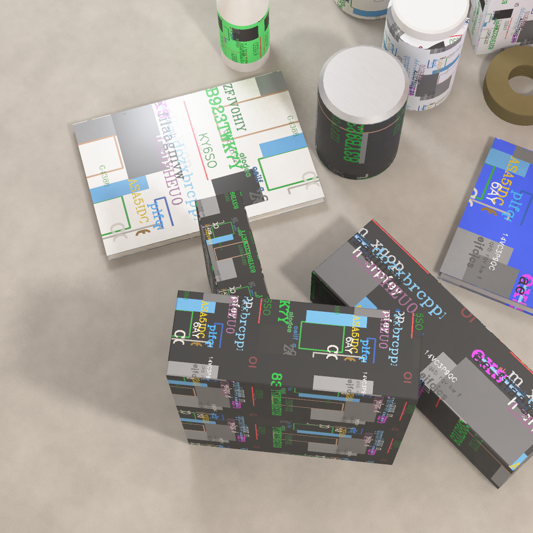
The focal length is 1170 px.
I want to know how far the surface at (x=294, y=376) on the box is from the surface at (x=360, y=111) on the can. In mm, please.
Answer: 267 millimetres
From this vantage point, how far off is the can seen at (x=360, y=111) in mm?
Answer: 933 millimetres
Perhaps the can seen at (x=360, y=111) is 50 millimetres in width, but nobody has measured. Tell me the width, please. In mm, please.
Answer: 72 millimetres
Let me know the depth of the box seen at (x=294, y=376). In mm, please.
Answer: 760 millimetres
